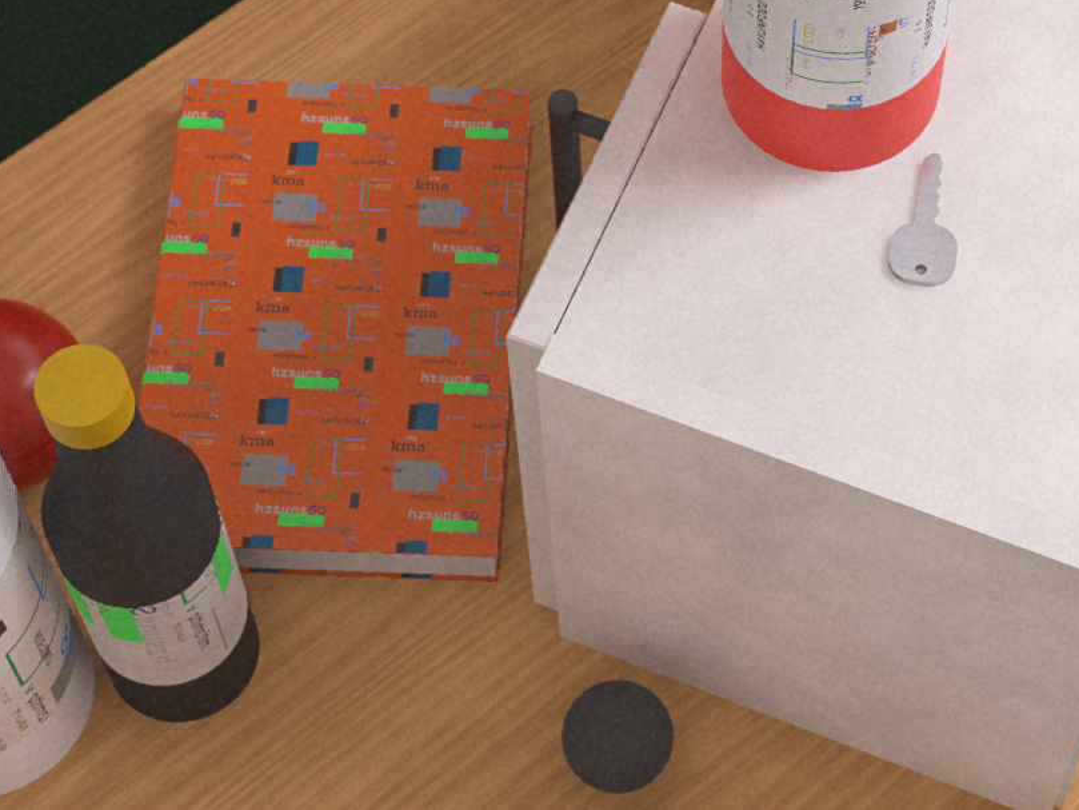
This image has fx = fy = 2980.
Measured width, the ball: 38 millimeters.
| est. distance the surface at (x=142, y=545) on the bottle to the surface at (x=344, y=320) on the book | 188 millimeters |
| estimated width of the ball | 38 millimeters |
